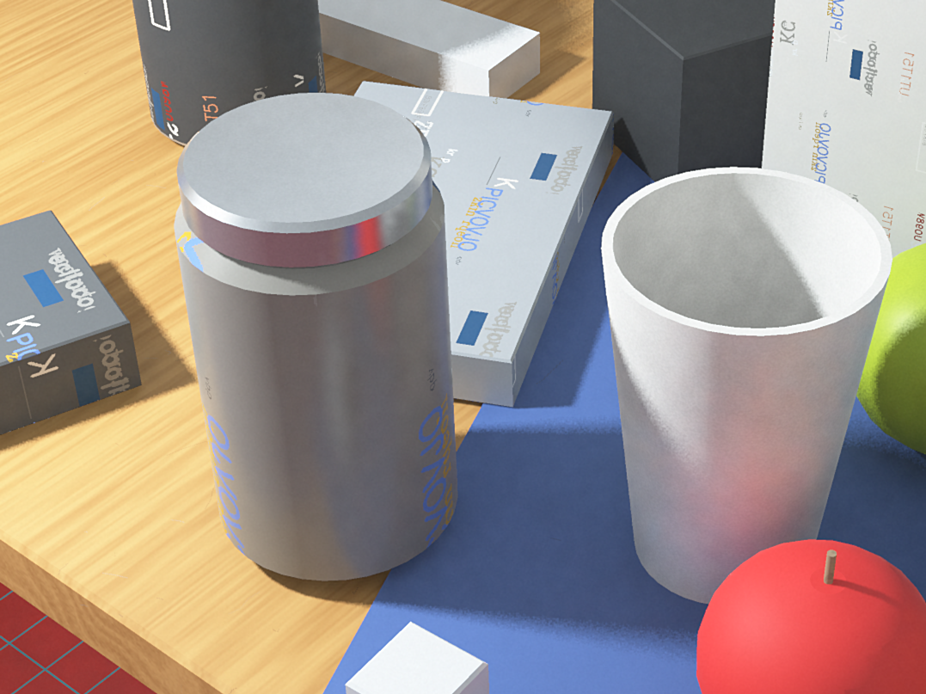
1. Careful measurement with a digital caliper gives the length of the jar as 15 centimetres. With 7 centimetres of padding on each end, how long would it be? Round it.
29 centimetres
